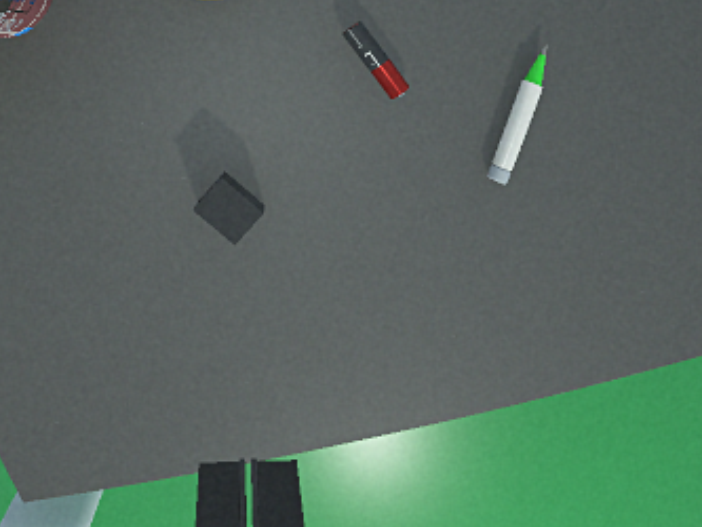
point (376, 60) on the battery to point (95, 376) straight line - 0.289 m
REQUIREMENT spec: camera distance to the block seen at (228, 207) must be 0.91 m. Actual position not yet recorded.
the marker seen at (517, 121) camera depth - 0.411 m
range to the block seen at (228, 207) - 0.399 m
